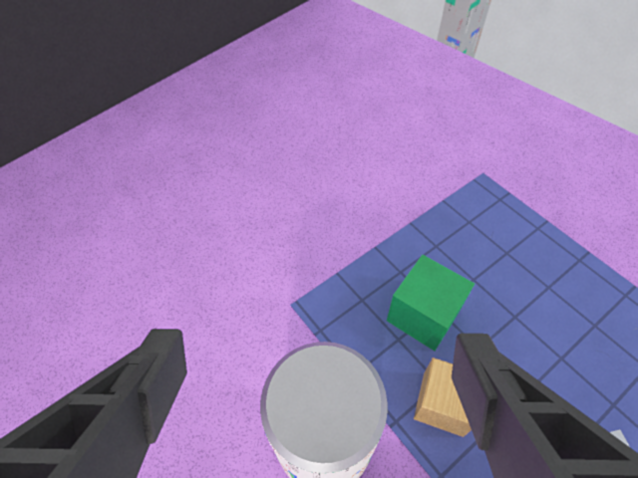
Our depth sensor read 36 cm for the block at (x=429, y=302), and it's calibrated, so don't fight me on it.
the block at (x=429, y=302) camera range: 36 cm
